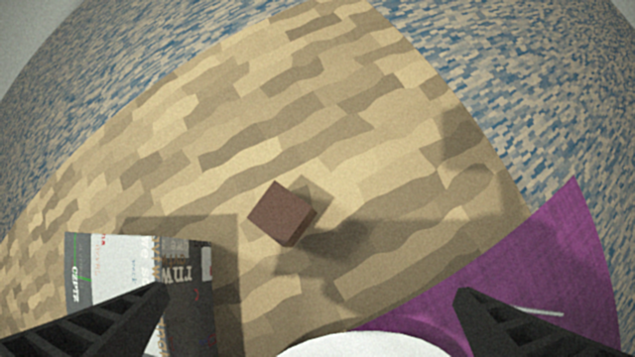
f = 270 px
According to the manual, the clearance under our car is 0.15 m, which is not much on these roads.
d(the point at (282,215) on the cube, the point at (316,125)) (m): 0.07
